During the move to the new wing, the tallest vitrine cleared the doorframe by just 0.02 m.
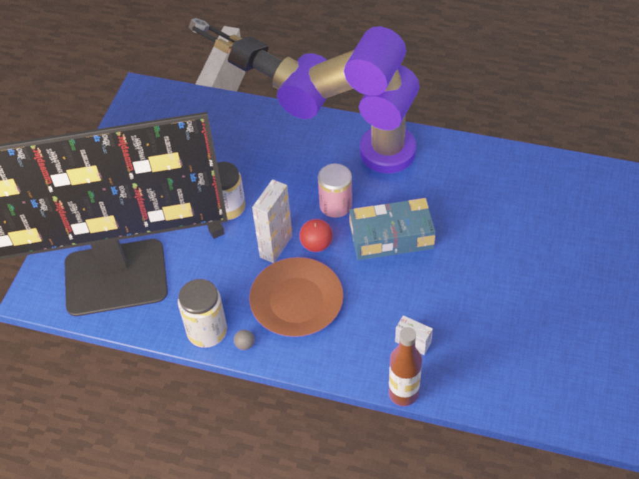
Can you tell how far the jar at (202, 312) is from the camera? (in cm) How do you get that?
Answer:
True size ≈ 8.3 cm
Endpoints: (182, 318), (222, 307)
Size in the image = √((222 - 182)² + (318 - 307)²) = 41 px
Focal length ≈ 960 px
Depth = focal length · true size / size in the image = 960 · 8.3 / 41 = 194.3 cm
